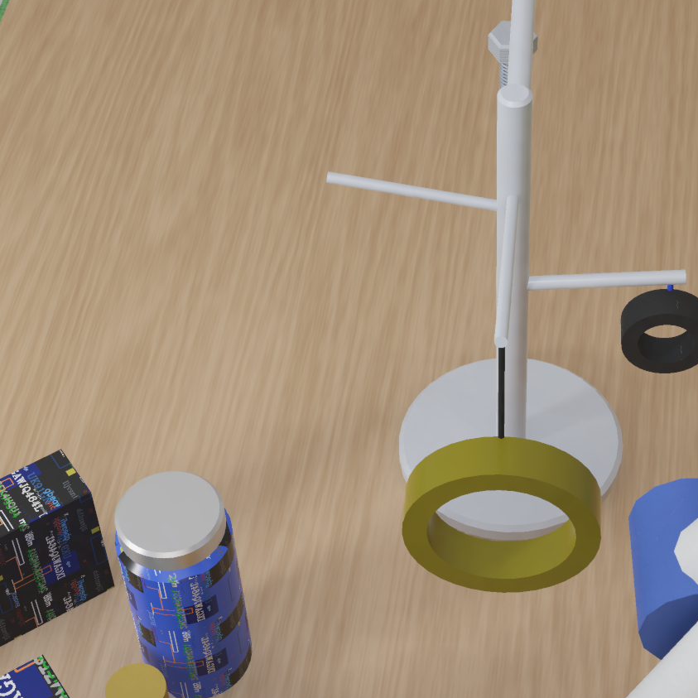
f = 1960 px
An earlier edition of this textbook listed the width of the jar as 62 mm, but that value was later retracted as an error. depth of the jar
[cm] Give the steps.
True size ≈ 5.8 cm
Opposite edges: (128, 598), (239, 571)
Size in the image = sqrt((239 - 128)^2 + (598 - 571)^2) = 114 px
Distance = focal length * true size / size in the image = 1960 * 5.8 / 114 = 99.7 cm
